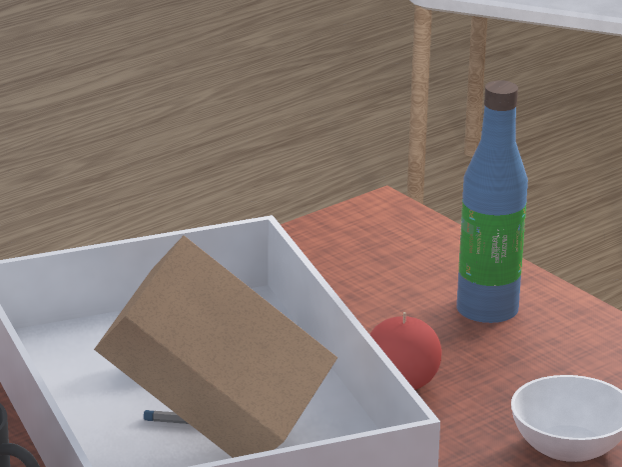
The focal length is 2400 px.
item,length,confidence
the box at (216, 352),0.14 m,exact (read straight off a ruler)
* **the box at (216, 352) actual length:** 0.14 m
